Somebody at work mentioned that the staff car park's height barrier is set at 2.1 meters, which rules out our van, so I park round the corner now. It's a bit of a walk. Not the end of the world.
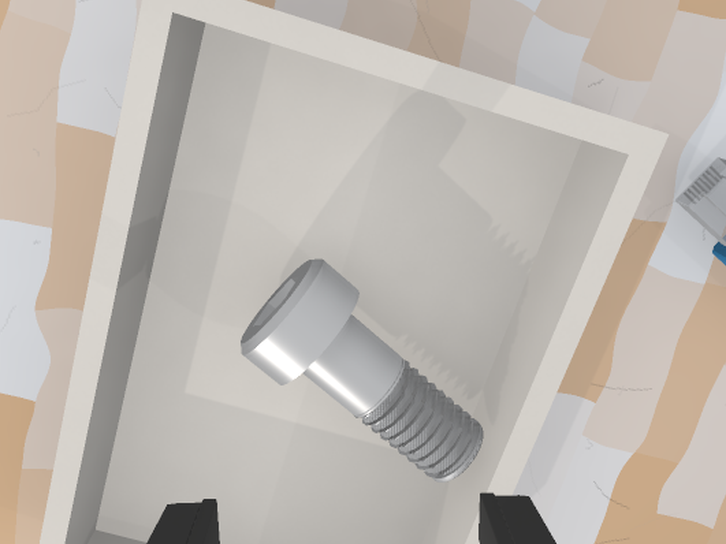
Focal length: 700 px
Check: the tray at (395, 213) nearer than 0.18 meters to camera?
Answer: Yes
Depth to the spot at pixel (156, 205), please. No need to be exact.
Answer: About 0.14 meters
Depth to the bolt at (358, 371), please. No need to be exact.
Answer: About 0.14 meters
